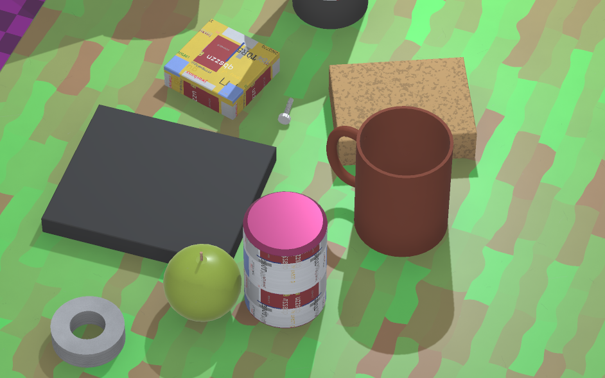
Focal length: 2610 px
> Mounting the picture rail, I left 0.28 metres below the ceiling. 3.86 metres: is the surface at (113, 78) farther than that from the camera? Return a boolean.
False
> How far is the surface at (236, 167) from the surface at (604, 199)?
0.35 metres.
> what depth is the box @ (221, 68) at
2.51 metres.
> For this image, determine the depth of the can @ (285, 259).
2.26 metres.
